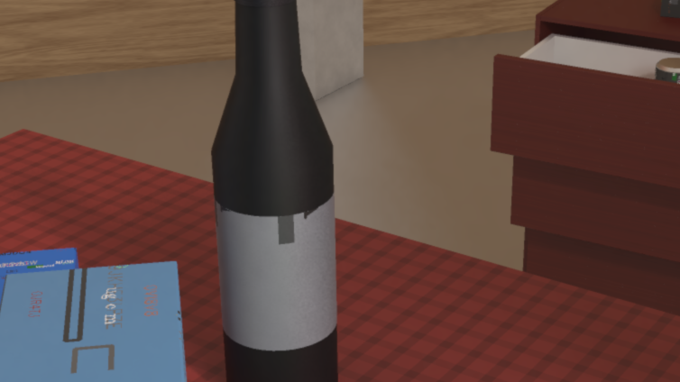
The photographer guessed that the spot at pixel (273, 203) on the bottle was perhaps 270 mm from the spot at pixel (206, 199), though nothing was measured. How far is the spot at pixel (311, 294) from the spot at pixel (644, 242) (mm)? 1282 mm
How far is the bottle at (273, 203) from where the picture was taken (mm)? 627 mm
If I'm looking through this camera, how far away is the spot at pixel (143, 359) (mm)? 425 mm
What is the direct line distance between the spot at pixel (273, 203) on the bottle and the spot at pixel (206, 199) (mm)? 302 mm
